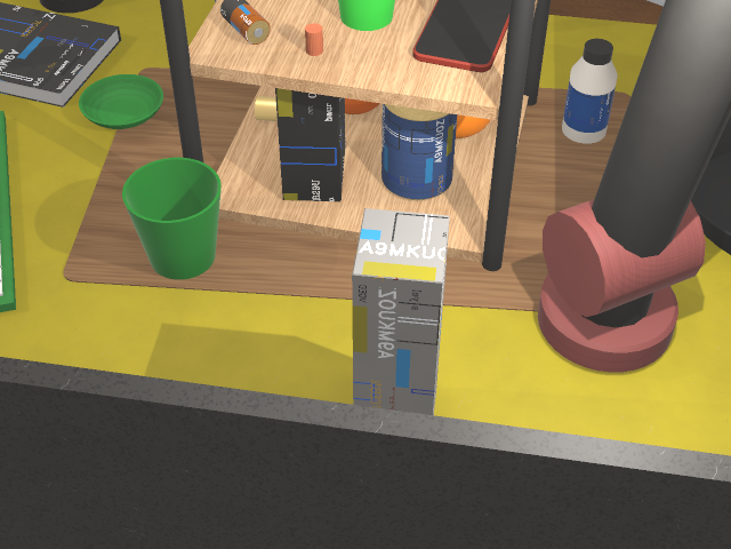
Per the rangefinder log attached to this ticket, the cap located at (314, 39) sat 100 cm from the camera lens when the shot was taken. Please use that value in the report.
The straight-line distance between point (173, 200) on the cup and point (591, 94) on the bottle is 45 cm.
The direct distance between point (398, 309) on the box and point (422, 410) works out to 12 cm.
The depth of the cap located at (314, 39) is 100 cm.
